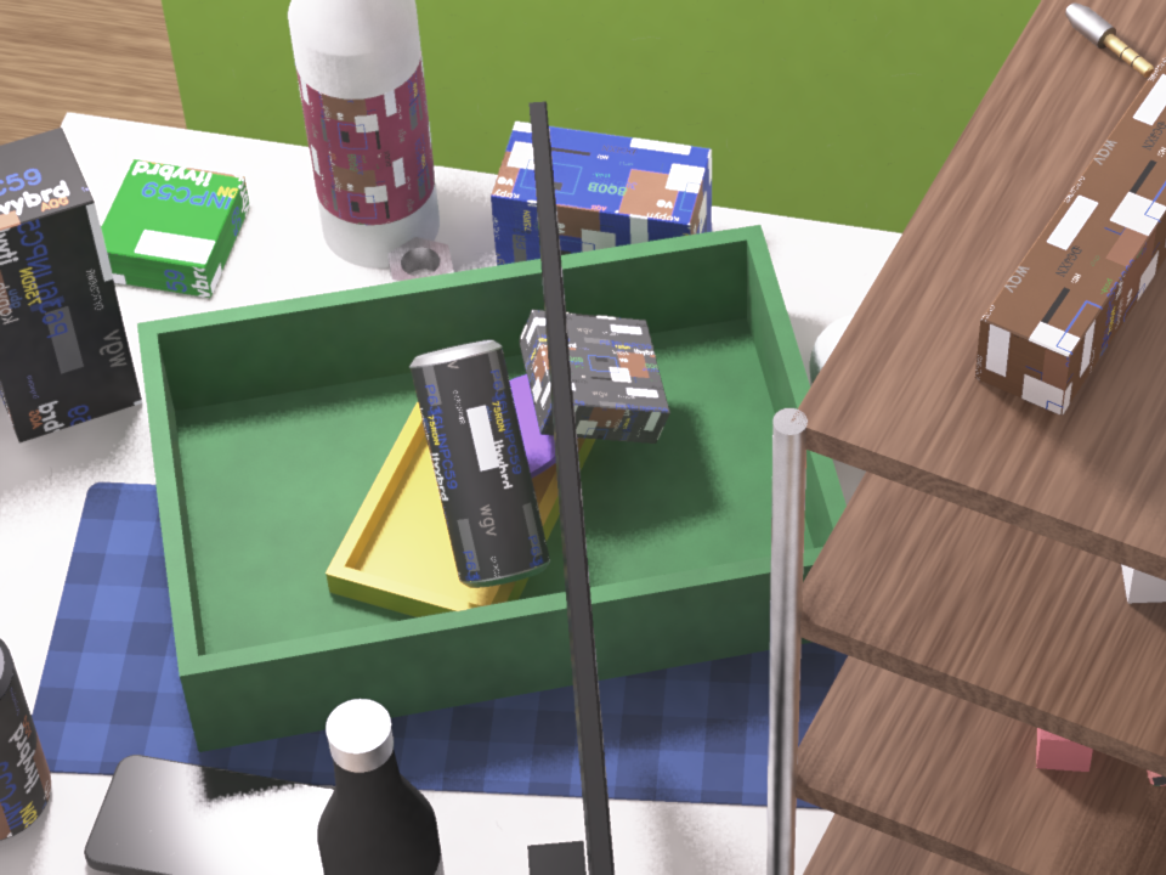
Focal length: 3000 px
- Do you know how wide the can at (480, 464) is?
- The can at (480, 464) measures 0.05 m across.
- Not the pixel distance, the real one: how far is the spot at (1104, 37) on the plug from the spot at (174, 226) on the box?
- As the crow flies, the spot at (1104, 37) on the plug to the spot at (174, 226) on the box is 0.72 m.
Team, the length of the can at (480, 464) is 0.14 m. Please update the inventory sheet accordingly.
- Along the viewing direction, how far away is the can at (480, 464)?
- The camera is separated from the can at (480, 464) by 1.74 m.
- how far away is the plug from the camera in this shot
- The camera is separated from the plug by 1.47 m.
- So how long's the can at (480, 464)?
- The overall length of the can at (480, 464) works out to 0.14 m.
